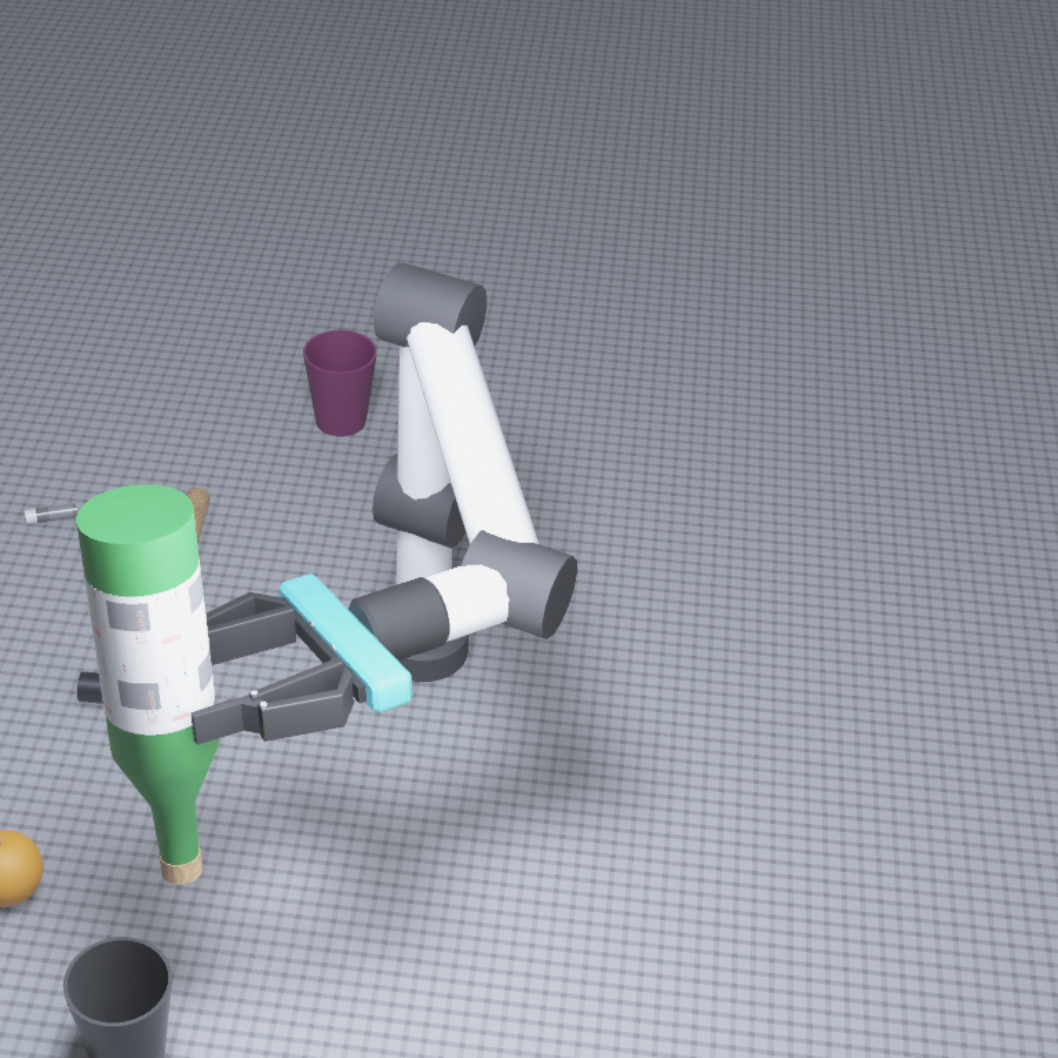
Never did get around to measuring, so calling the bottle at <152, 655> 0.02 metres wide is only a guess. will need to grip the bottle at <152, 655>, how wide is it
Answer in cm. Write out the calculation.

Depth ≈ 135.8 cm
Opposite edges: (102, 692), (213, 676)
Size in pixels = √((213 − 102)² + (692 − 676)²) = 112 px
Focal length ≈ 2020 px
Real size = depth × size in pixels ÷ focal length = 135.8 × 112 ÷ 2020 = 7.5 cm
